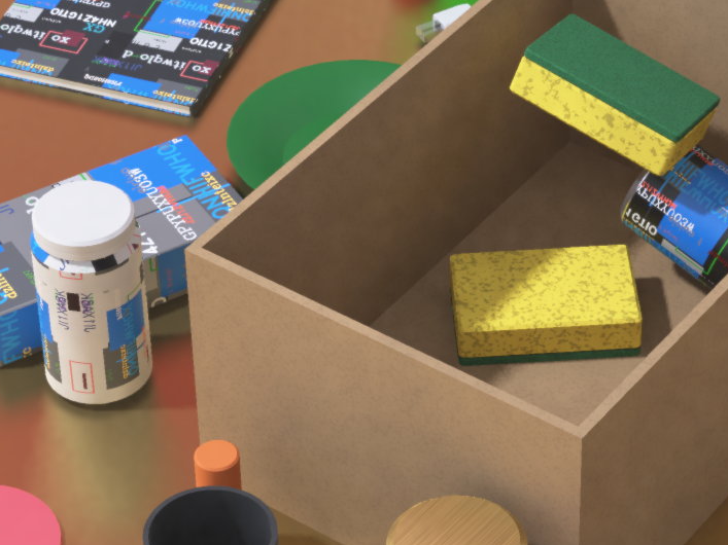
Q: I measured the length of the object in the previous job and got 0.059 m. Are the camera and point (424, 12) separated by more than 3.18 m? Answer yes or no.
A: No
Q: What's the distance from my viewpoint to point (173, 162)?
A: 2.05 m
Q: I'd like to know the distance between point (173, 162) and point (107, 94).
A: 0.14 m
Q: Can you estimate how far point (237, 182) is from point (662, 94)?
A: 0.31 m
